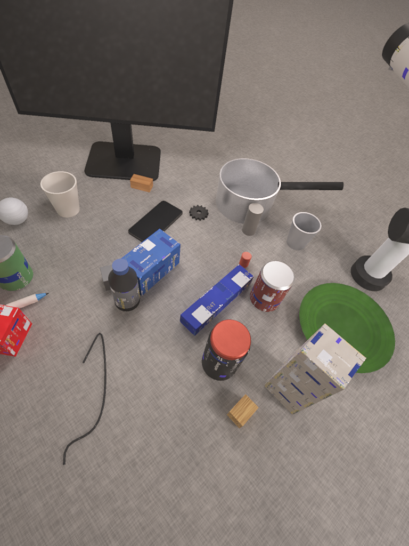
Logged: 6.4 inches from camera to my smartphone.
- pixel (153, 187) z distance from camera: 36 inches.
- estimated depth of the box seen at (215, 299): 27 inches.
